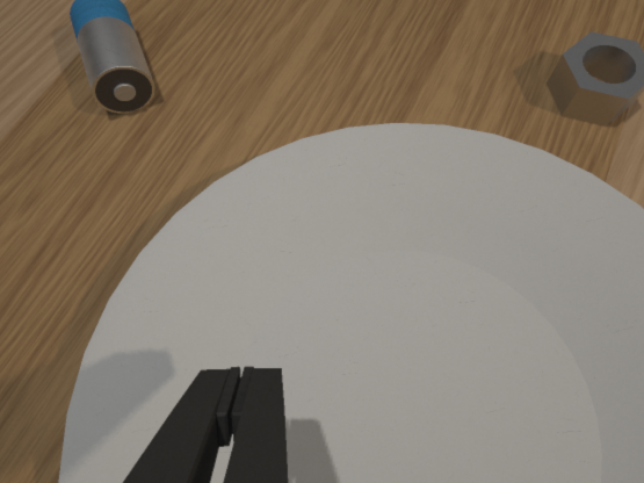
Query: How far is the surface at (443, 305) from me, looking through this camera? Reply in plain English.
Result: The surface at (443, 305) sits about 166 mm away.
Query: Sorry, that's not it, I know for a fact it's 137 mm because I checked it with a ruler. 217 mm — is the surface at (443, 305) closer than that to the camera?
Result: yep
